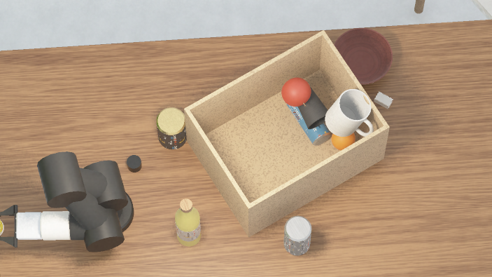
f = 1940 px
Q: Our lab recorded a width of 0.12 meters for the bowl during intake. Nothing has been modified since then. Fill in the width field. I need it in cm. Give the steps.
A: Real size ≈ 12.0 cm (as stated)
No estimate is needed, so the answer is 12.0 cm.
